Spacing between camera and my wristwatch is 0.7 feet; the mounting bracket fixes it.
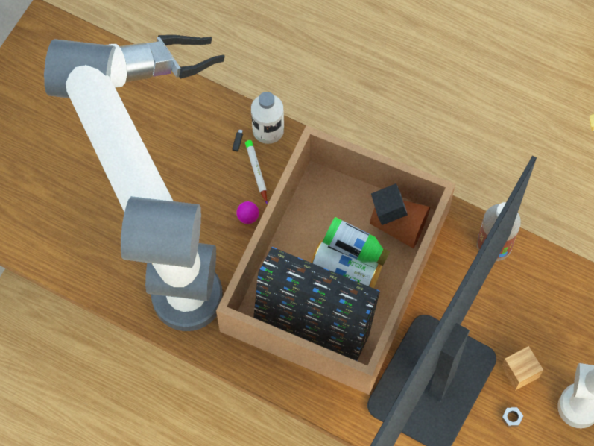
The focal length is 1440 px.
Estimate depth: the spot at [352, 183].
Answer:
9.1 feet.
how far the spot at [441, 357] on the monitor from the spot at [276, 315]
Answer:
1.2 feet.
